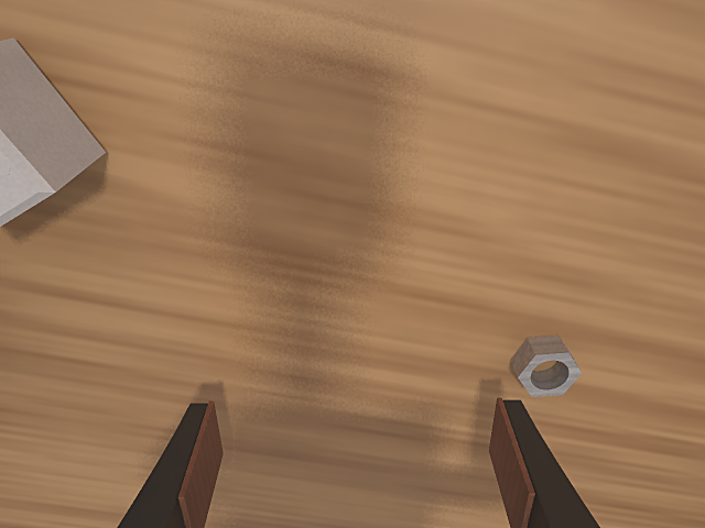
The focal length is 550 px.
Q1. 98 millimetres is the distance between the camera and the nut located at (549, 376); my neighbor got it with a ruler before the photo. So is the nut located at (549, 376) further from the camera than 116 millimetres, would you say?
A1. No

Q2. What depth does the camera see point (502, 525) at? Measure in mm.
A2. 121 millimetres

